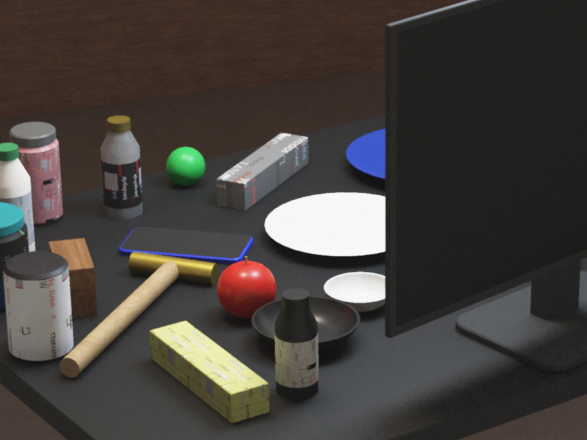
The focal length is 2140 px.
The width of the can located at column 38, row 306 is 0.07 m.
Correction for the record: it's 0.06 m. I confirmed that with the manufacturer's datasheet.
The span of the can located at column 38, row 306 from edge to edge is 0.06 m.
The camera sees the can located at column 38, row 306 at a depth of 1.97 m.
